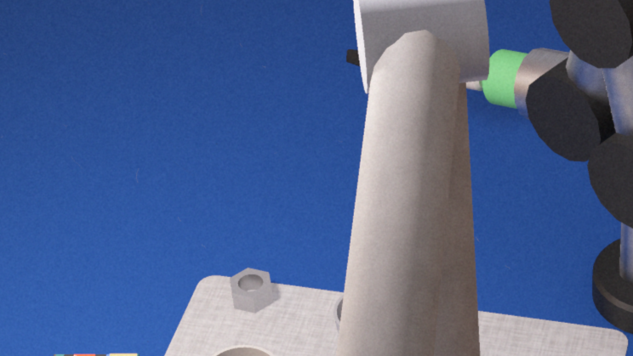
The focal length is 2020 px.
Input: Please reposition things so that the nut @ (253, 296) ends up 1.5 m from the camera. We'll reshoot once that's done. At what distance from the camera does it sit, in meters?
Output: ~1.94 m
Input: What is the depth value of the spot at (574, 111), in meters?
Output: ~1.864 m
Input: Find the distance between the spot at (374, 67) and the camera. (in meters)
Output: ~1.071 m
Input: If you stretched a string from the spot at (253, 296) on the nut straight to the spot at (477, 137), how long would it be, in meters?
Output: ~0.343 m
